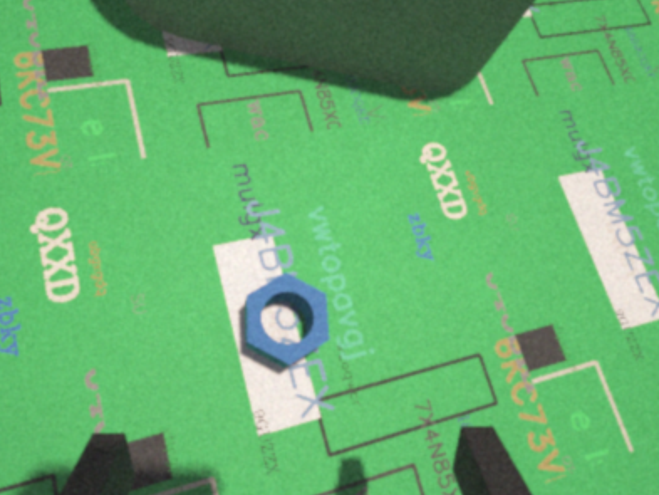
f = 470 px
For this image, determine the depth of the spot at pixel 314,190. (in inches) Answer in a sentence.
Along the camera's viewing axis, the spot at pixel 314,190 is 8.8 inches out.
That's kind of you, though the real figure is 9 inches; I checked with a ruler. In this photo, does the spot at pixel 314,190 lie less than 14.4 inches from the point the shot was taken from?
yep
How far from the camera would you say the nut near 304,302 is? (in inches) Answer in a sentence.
Measured from the camera, the nut near 304,302 is 7.8 inches away.
